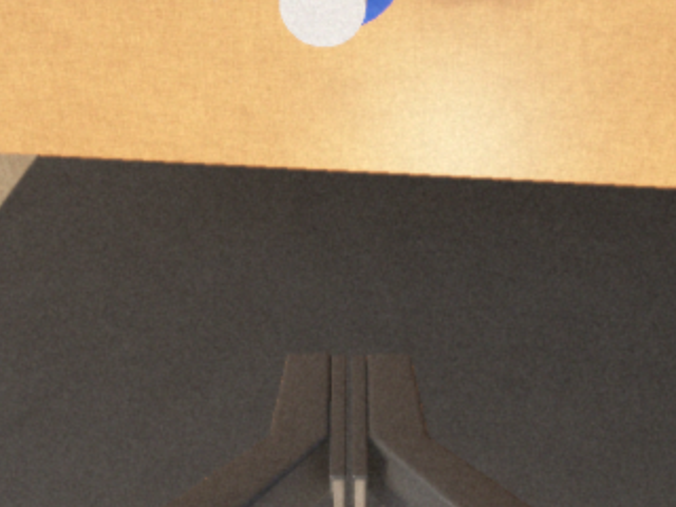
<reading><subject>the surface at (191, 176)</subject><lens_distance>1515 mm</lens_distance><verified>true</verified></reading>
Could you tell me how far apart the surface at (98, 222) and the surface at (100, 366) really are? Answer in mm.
334 mm
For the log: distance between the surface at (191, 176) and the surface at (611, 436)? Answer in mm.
828 mm
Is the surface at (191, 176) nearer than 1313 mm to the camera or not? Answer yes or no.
no
